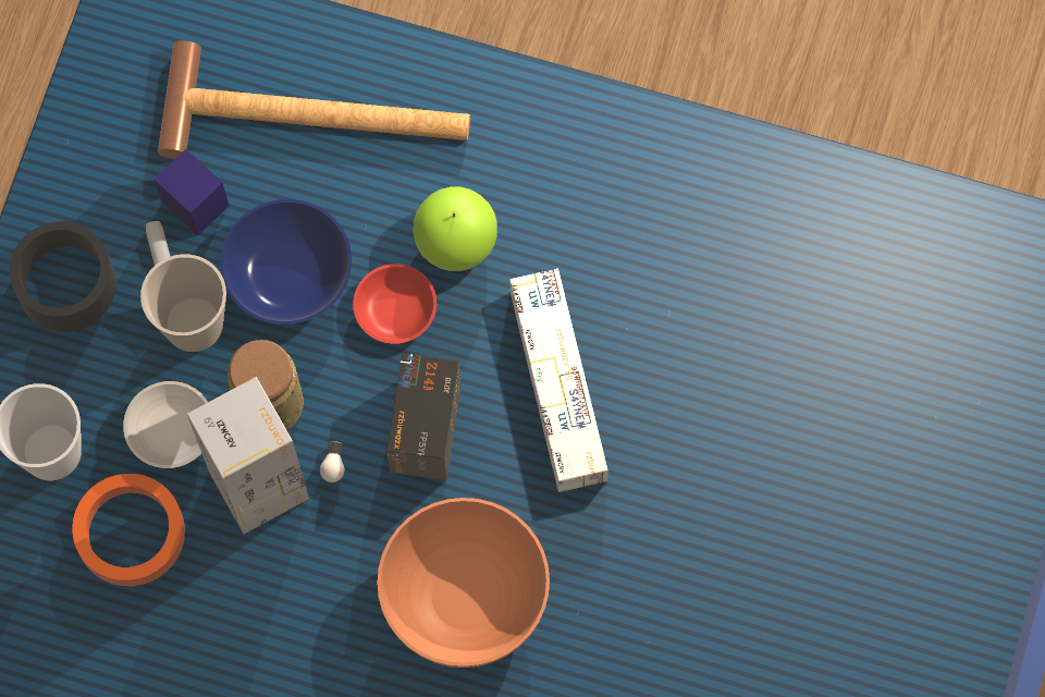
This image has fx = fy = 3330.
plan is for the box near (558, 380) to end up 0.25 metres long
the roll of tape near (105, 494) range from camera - 3.04 metres
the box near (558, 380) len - 0.2 metres
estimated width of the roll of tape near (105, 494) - 0.1 metres
